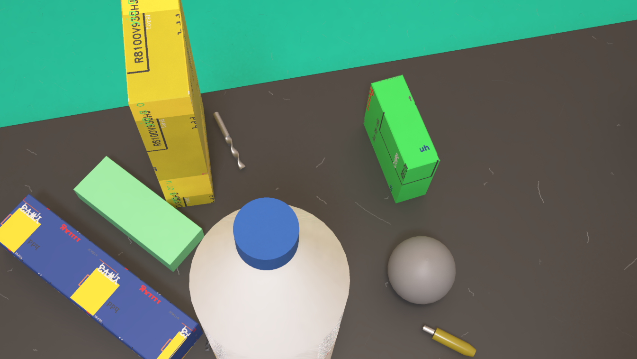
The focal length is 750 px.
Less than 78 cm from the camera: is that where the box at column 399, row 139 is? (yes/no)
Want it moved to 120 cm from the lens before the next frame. yes
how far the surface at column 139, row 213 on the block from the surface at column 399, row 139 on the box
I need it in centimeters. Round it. 23 cm or so.
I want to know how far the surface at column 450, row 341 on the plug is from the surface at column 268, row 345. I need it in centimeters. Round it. I'd say 28 cm.
